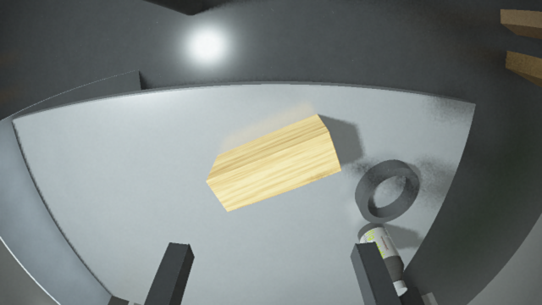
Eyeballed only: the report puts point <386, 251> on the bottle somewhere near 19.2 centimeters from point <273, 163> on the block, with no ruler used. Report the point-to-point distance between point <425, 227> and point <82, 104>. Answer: The straight-line distance between point <425, 227> and point <82, 104> is 64.1 centimeters.
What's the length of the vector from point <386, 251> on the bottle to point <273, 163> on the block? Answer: As the crow flies, point <386, 251> on the bottle to point <273, 163> on the block is 22.4 centimeters.
